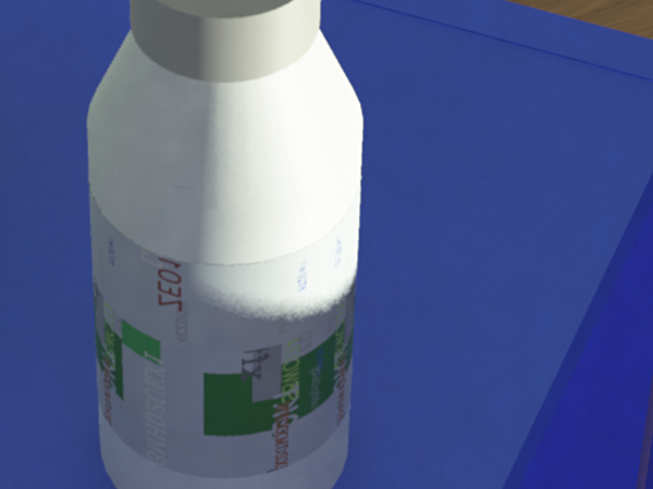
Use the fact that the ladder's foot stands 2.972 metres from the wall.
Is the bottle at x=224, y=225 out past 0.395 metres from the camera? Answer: yes
